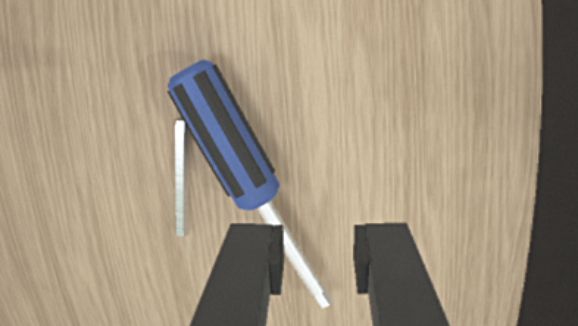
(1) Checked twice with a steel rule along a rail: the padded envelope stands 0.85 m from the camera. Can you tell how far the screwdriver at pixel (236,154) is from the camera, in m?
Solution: 0.21 m.
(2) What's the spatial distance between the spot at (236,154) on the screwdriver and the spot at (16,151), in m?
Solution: 0.15 m.
